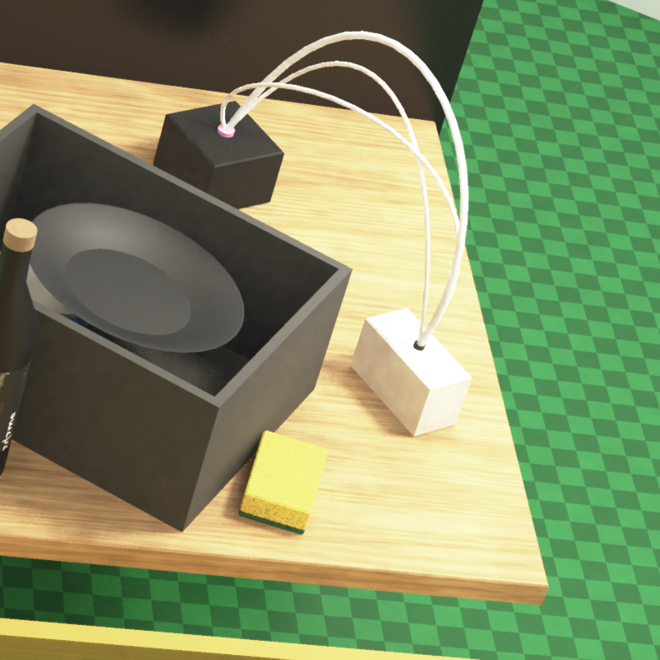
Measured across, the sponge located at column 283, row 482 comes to 7 centimetres.
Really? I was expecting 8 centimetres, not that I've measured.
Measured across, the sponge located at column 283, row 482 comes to 7 centimetres.
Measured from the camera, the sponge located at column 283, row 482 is 312 centimetres away.
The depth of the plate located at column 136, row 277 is 318 centimetres.
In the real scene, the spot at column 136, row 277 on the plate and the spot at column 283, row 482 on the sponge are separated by 27 centimetres, point to point.
